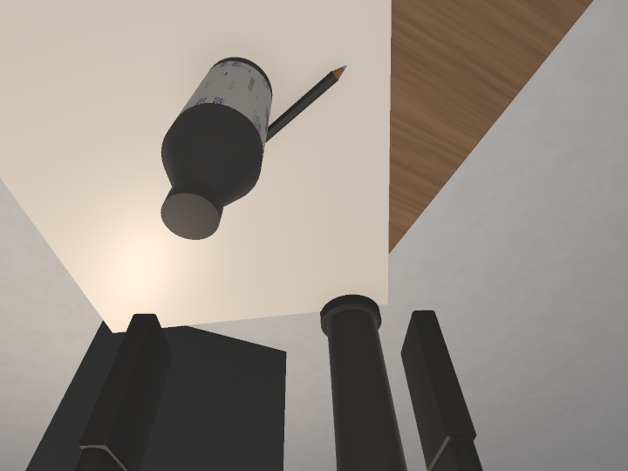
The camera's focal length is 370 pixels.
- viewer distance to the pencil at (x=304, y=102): 354 mm
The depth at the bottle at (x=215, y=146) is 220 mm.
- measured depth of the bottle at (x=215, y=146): 220 mm
